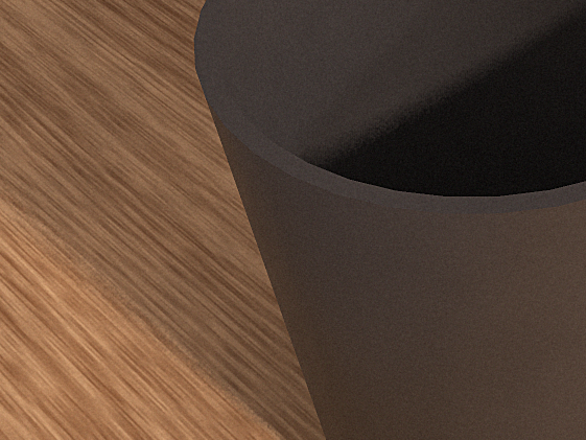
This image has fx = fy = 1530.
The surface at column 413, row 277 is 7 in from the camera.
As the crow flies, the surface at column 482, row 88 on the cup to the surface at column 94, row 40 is 5 in.
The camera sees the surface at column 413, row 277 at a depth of 7 in.
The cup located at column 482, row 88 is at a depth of 9 in.
